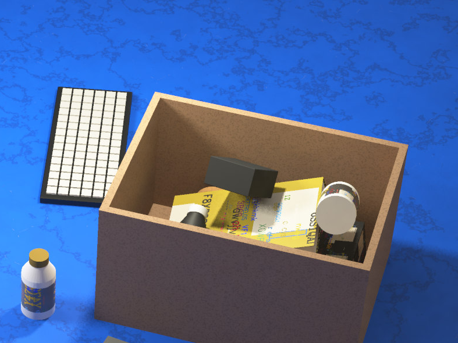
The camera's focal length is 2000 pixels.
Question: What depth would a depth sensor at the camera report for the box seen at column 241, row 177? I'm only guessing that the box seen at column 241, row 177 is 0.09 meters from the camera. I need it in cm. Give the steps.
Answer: Actual size ≈ 4.9 cm
Endpoints: (236, 192), (245, 161)
Size in the image = sqrt((245 - 236)^2 + (192 - 161)^2) = 32 px
Depth = focal length * actual size / size in the image = 2000 * 4.9 / 32 = 306.2 cm
